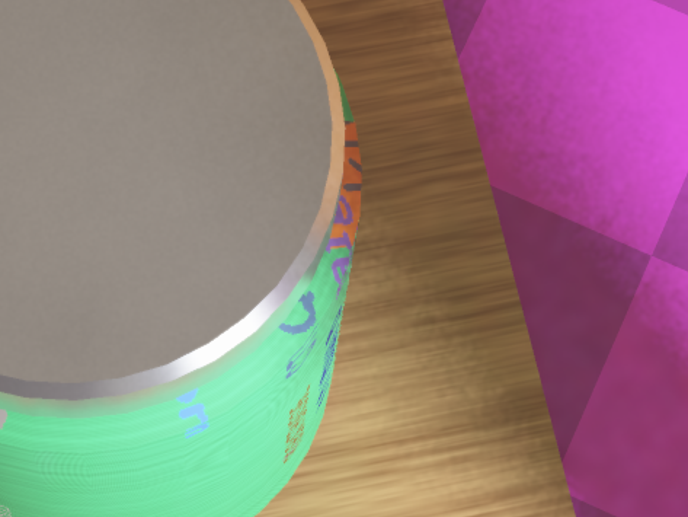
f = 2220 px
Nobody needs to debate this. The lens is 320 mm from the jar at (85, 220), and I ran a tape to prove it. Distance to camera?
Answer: Measured from the camera, the jar at (85, 220) is 320 mm away.
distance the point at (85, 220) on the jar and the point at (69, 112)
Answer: Going straight from the point at (85, 220) on the jar to the point at (69, 112) covers 17 mm.
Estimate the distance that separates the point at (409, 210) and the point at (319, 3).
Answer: The distance from the point at (409, 210) to the point at (319, 3) is 49 mm.
